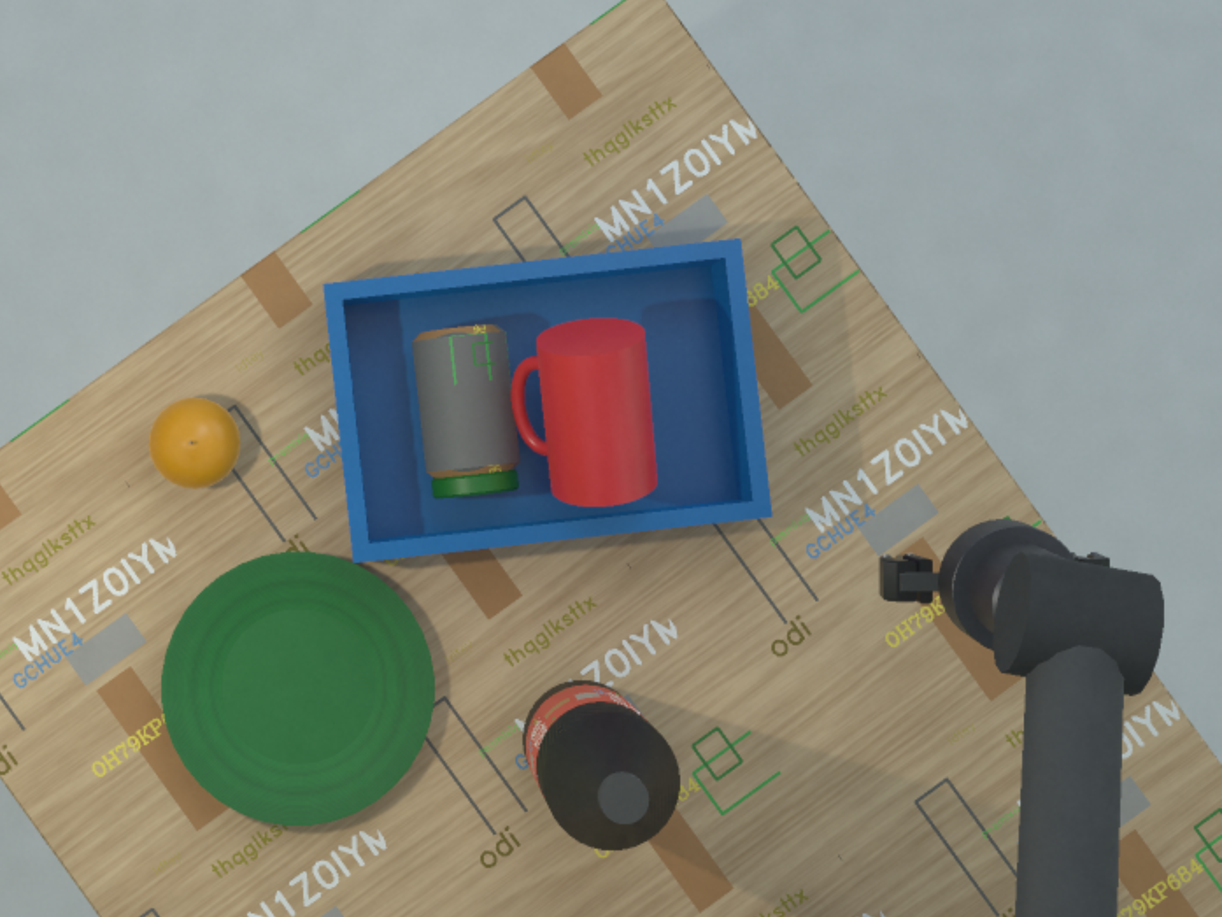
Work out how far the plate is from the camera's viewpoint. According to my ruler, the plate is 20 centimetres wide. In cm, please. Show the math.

Actual size ~ 20.0 cm (as stated)
Opposite edges: (162, 689), (433, 689)
Size in pixels = 433 - 162 = 271 px
Focal length ~ 2420 px
Depth = focal length * actual size / size in pixels = 2420 * 20.0 / 271 = 178.6 cm
